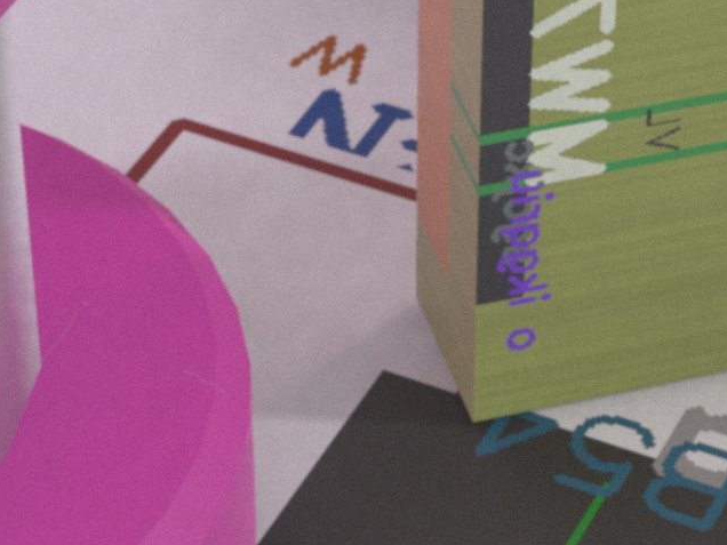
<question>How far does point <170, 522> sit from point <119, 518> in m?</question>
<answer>around 0.006 m</answer>
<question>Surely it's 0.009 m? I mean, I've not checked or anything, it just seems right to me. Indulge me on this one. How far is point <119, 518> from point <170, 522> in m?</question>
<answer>around 0.006 m</answer>
